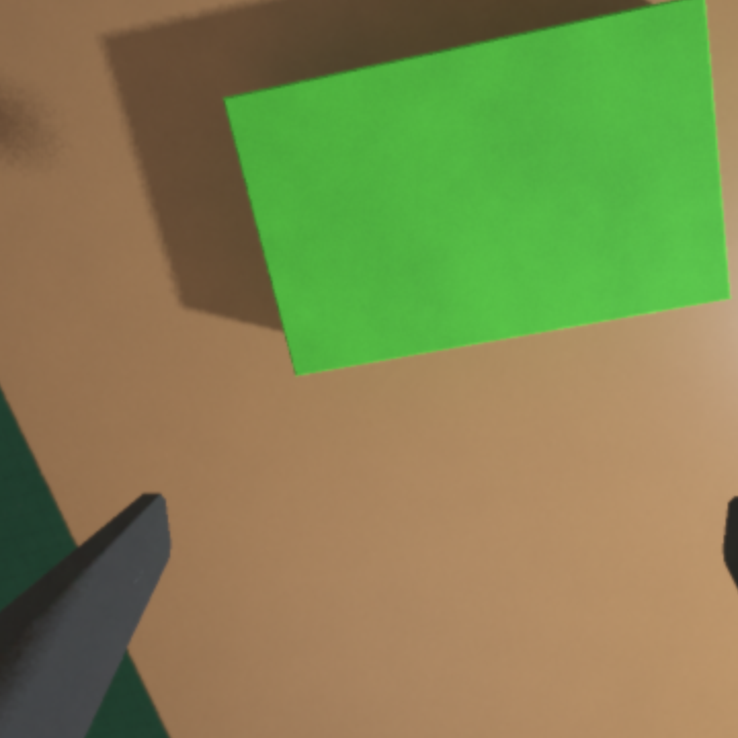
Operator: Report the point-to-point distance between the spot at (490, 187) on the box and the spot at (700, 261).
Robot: 69 mm
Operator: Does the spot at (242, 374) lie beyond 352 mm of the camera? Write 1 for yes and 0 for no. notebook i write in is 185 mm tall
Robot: 0
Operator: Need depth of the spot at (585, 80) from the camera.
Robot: 199 mm
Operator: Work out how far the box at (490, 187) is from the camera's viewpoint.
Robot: 212 mm
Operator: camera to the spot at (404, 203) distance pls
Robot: 216 mm
